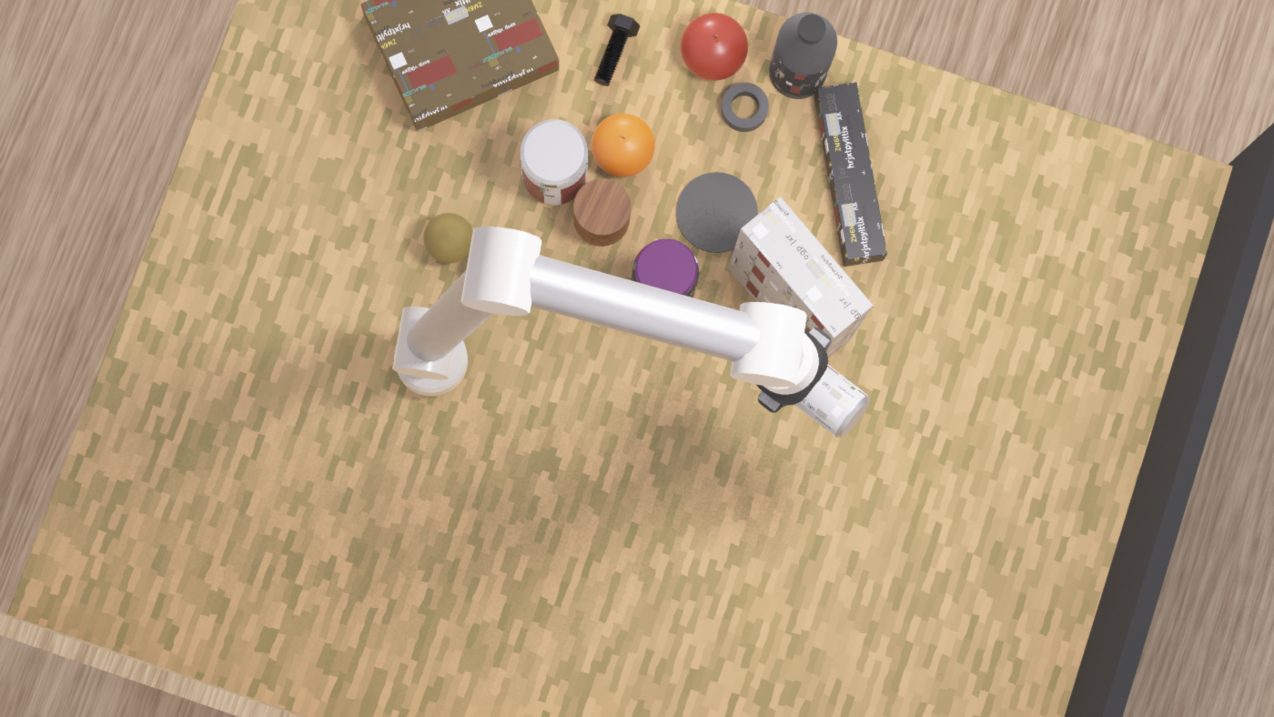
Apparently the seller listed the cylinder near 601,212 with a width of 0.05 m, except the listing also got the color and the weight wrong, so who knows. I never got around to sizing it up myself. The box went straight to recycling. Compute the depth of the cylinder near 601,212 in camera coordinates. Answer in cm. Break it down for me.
Real size ~ 6.3 cm
Opposite edges: (573, 212), (630, 212)
Apparent size = 630 - 573 = 57 px
Focal length ~ 2580 px
Distance from the camera = focal length * real size / apparent size = 2580 * 6.3 / 57 = 285.2 cm
